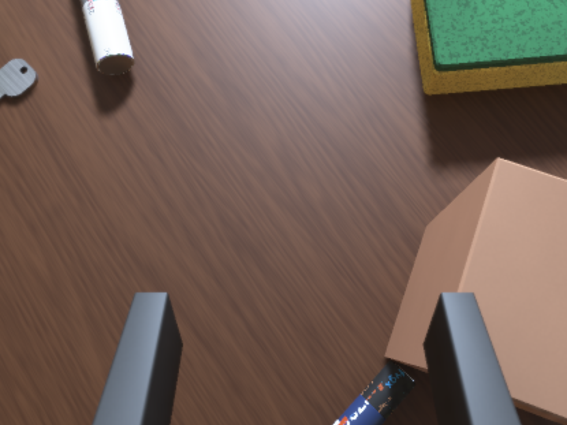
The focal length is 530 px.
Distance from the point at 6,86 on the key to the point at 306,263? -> 175 millimeters
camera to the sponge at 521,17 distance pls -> 235 millimeters
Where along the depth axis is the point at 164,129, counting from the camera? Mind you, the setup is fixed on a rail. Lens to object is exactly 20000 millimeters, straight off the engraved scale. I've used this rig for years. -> Roughly 264 millimeters. The 20000 millimeters figure must have the wrong number or unit.
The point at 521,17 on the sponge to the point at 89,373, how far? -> 249 millimeters
